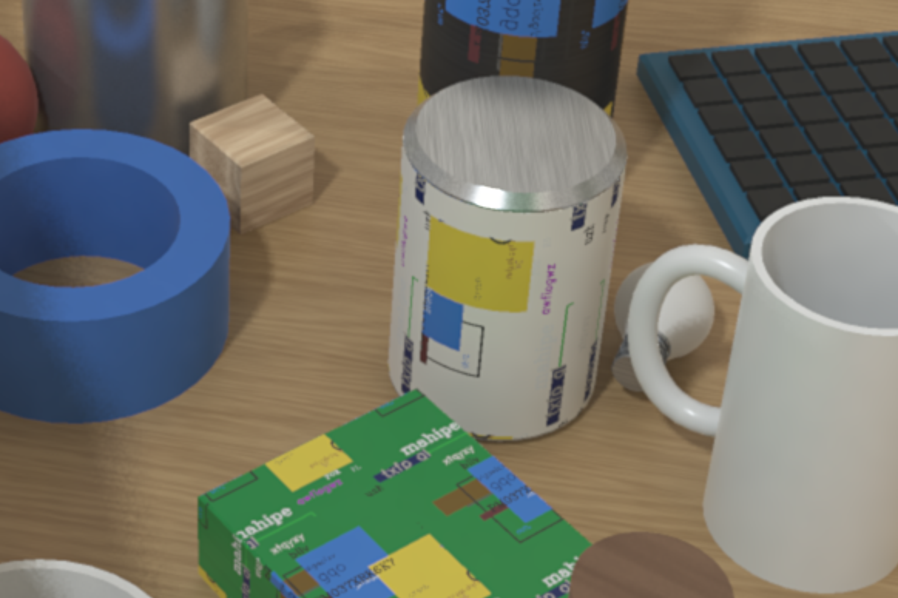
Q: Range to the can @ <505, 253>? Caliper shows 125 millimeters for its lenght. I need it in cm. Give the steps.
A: Actual size = 12.5 cm (from the question)
Opposite edges: (495, 439), (519, 78)
Size in pixels = √((519 − 495)² + (439 − 78)²) = 362 px
Focal length ≈ 2190 px
Distance from the camera = focal length × actual size ÷ size in pixels = 2190 × 12.5 ÷ 362 = 75.6 cm
